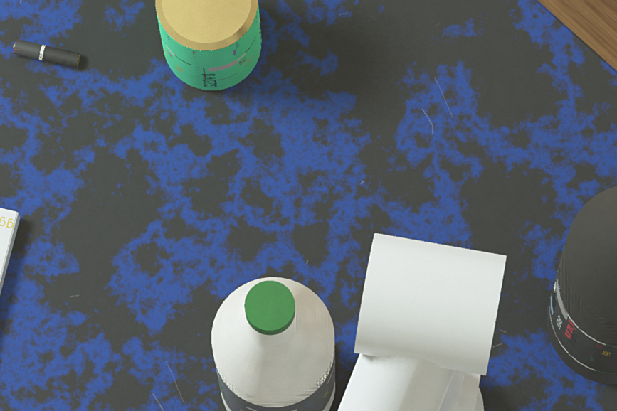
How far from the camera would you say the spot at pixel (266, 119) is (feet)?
8.9

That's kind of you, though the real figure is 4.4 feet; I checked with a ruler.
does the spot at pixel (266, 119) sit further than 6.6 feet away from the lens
no

